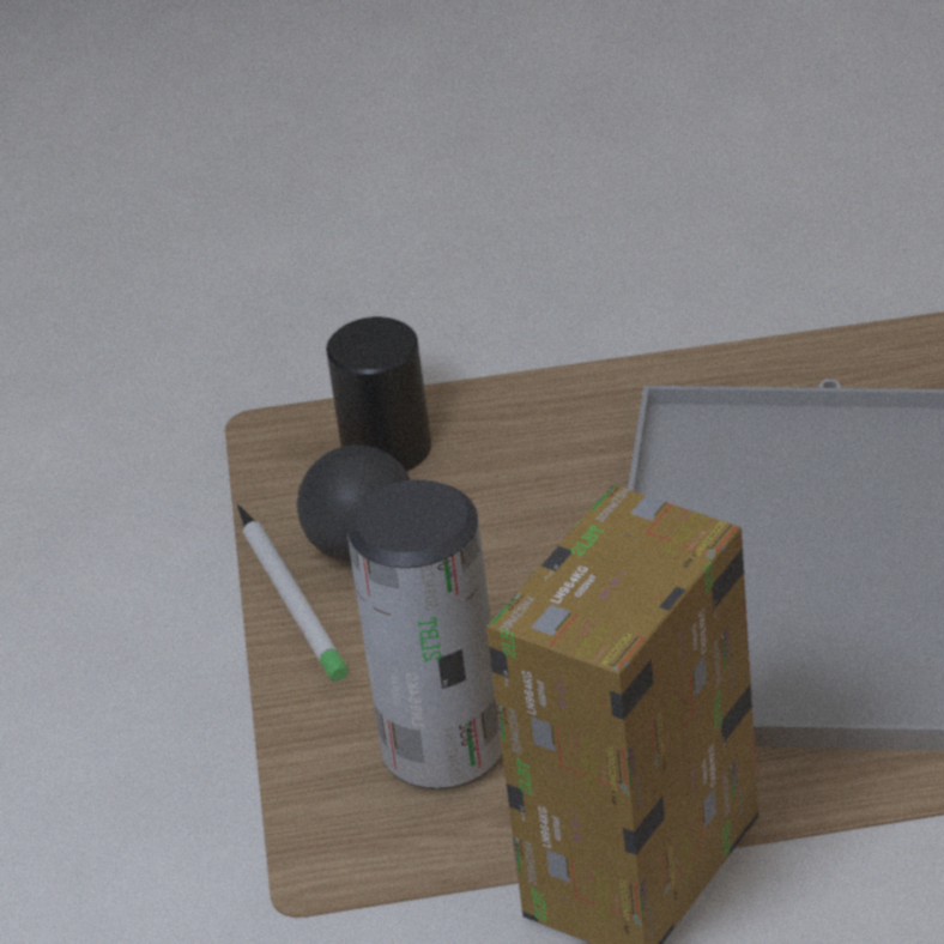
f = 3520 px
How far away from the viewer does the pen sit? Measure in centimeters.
157 cm.
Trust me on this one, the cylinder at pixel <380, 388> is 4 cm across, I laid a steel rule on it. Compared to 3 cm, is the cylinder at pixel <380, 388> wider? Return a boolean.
True
